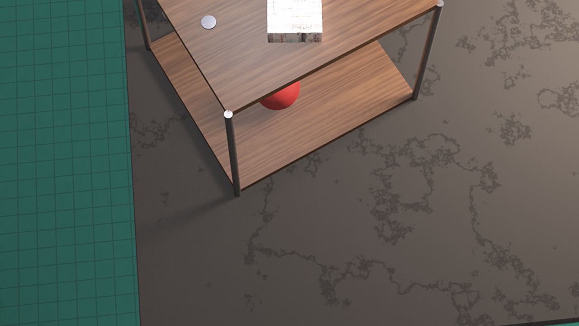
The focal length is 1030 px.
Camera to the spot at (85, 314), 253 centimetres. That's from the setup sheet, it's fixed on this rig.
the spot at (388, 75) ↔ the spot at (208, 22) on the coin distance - 42 centimetres
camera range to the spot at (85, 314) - 253 centimetres
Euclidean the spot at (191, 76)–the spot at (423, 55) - 41 centimetres
